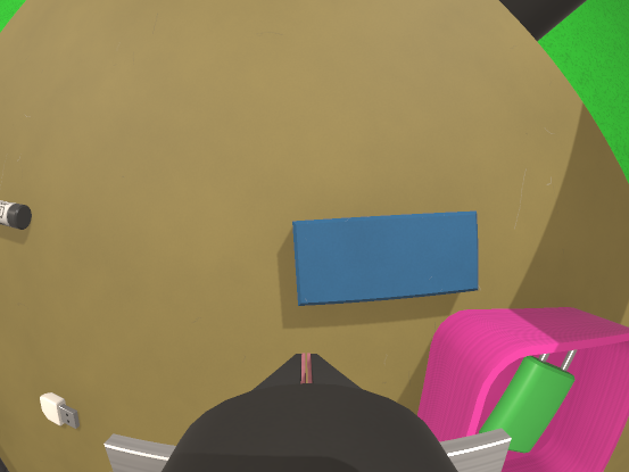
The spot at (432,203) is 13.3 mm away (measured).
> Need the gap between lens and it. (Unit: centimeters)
Roughly 13.3 centimeters. The 13.3 mm figure must have the wrong number or unit.
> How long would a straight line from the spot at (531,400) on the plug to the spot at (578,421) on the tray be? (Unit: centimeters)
4.6 centimeters.
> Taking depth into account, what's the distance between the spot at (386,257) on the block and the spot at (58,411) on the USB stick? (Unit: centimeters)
20.3 centimeters.
